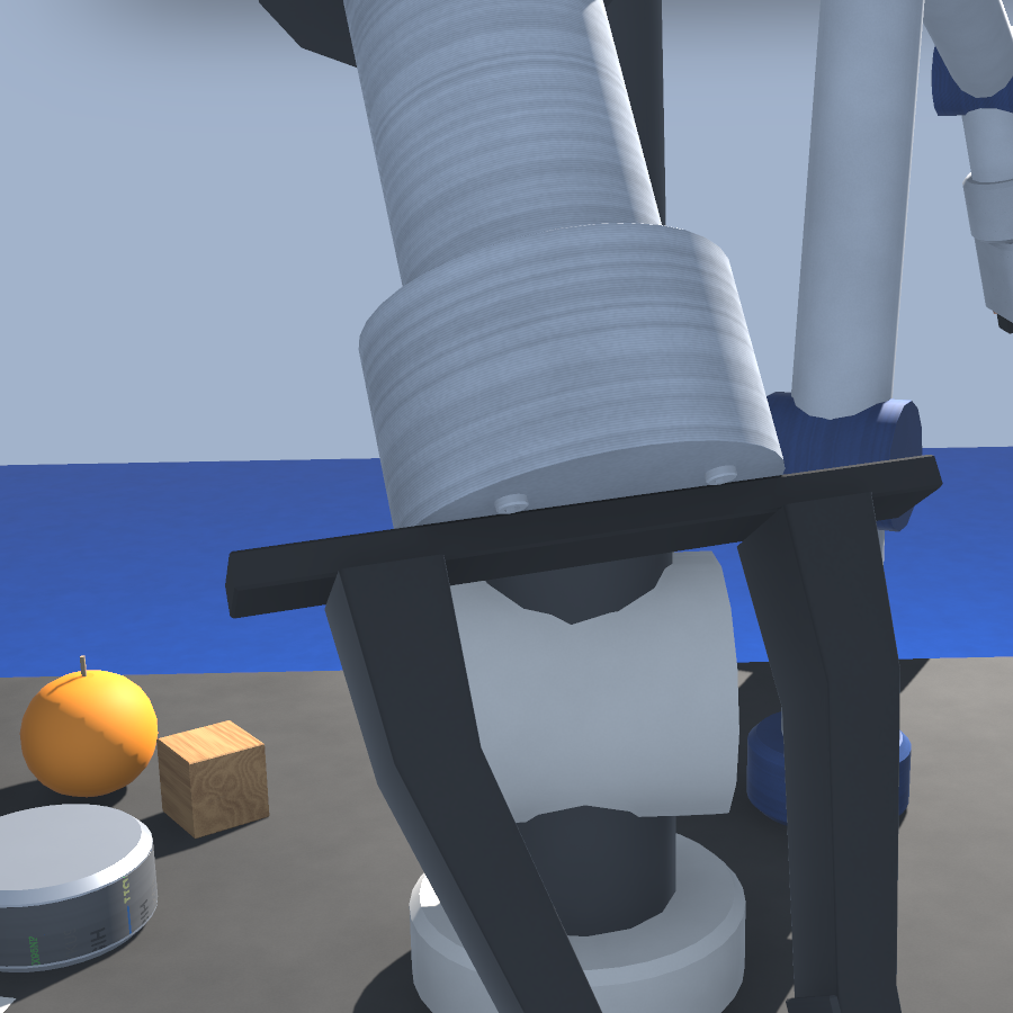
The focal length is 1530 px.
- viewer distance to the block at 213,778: 70.1 cm
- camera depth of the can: 58.6 cm
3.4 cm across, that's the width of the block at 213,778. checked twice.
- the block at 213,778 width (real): 3.4 cm
